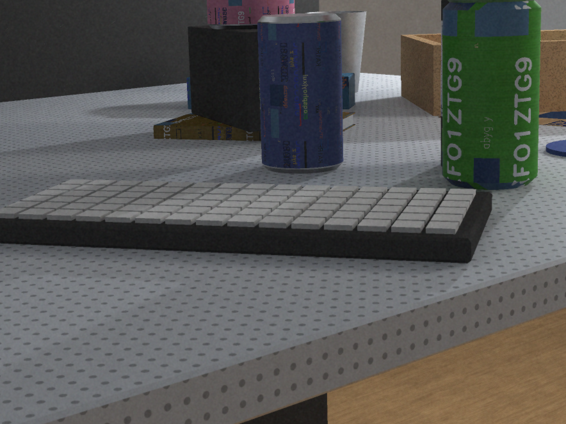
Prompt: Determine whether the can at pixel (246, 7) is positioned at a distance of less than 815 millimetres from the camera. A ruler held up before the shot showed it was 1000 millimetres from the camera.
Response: no

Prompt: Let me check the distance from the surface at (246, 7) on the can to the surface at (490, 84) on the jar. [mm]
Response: 328

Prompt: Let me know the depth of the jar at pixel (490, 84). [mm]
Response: 739

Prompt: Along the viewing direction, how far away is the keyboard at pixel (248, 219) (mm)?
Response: 615

